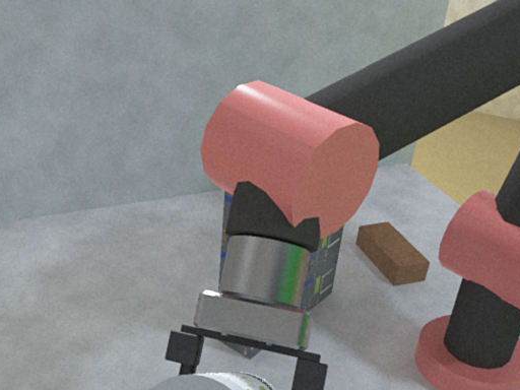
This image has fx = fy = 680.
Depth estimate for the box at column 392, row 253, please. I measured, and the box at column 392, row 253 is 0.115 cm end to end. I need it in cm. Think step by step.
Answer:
0.115 cm can't be right, so I'll go by the picture.
Physical size: about 11.5 cm
Edge pixels: (363, 225), (418, 280)
Size in the image = sqrt((418 - 363)^2 + (280 - 225)^2) = 78 px
Distance = focal length * physical size / size in the image = 680 * 11.5 / 78 = 100.3 cm
